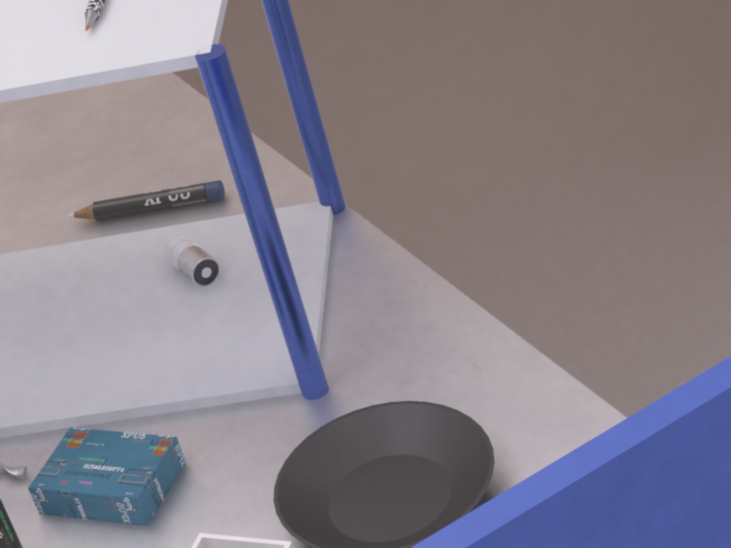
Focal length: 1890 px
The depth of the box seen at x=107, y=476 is 1.36 m.
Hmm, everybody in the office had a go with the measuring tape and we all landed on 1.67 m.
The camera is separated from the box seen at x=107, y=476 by 1.67 m.
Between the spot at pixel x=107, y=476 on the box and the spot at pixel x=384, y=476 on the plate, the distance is 0.25 m.
